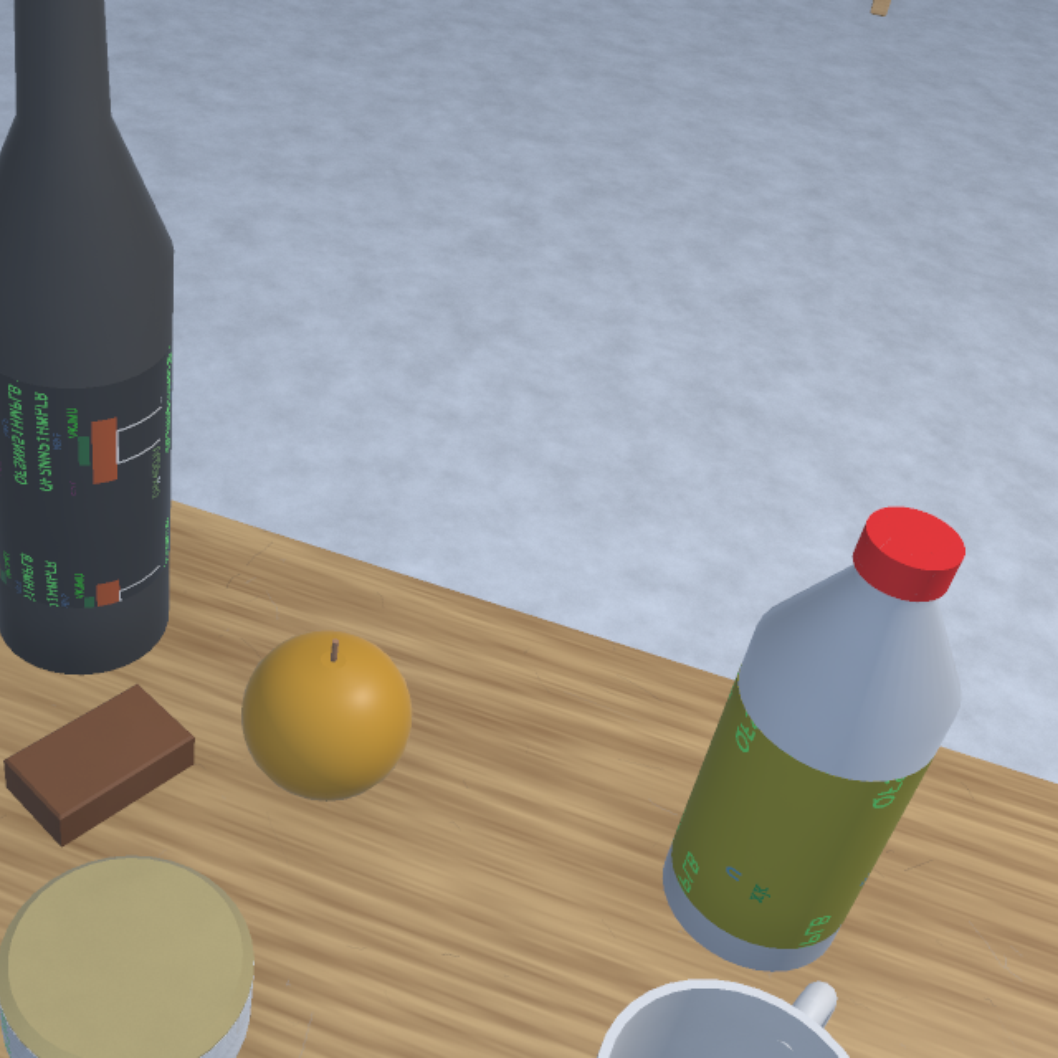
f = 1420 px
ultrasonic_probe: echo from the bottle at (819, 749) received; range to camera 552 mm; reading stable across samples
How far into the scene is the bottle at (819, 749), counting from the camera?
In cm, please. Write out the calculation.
Distance from the camera ≈ 55.2 cm (your figure)
There's nothing to calculate: the depth is 55.2 cm.
